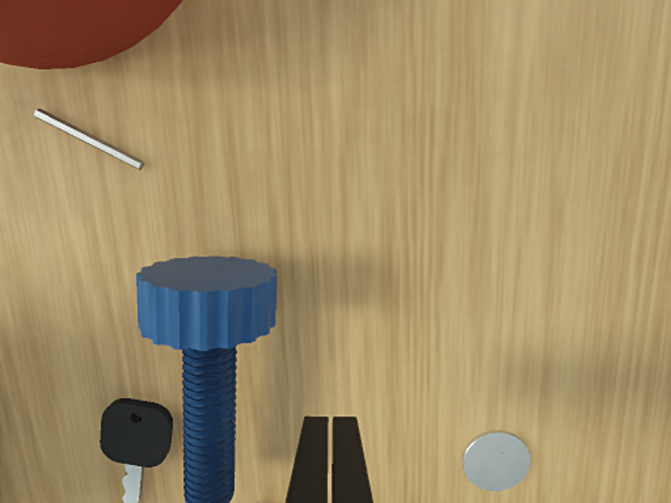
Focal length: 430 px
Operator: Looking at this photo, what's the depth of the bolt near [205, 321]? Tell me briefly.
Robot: 11 cm or so.
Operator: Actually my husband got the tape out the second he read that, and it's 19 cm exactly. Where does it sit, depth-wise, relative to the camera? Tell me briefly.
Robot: 19 cm.
